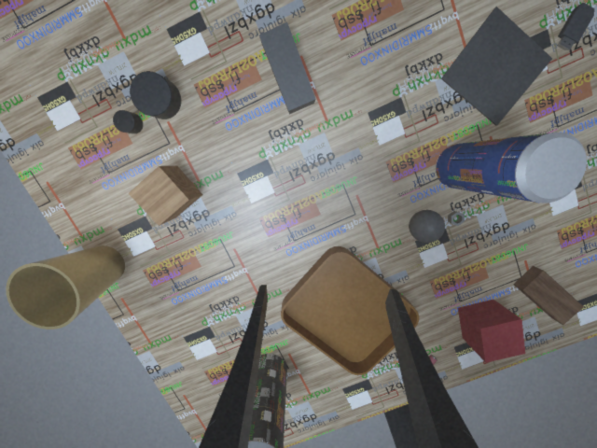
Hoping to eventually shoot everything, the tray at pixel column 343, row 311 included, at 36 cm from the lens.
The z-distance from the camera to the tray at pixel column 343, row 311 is 37.6 cm.
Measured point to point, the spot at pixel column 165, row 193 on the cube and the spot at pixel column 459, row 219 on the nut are 35.2 cm apart.
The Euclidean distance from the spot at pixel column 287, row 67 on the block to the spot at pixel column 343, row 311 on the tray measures 30.6 cm.
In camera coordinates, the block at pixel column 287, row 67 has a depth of 29.2 cm.
